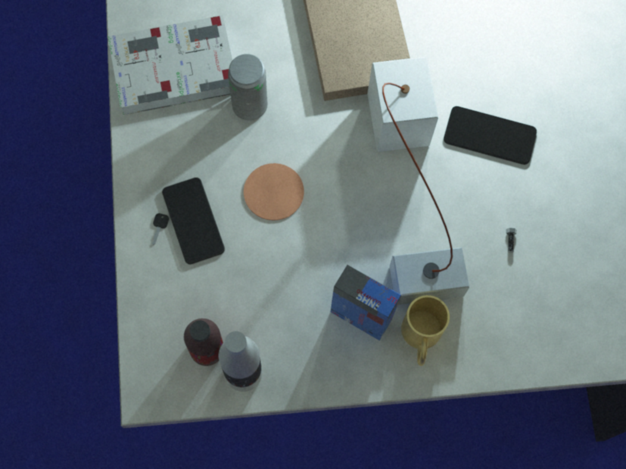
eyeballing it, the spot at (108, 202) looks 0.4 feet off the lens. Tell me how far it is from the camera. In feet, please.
8.6
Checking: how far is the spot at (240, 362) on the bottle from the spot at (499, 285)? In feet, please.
1.6
